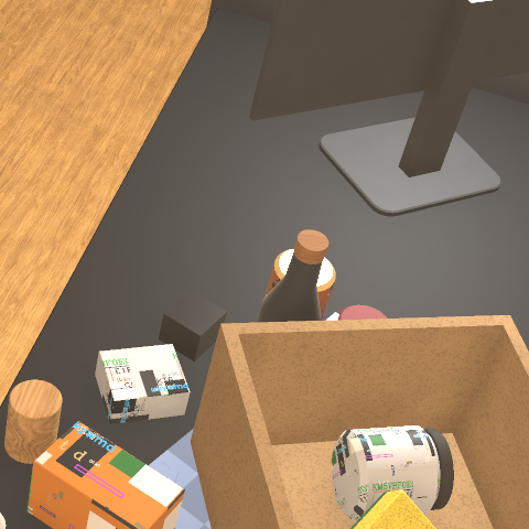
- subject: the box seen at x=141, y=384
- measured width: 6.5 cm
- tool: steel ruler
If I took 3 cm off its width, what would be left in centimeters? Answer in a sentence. It works out to 3.5 cm.
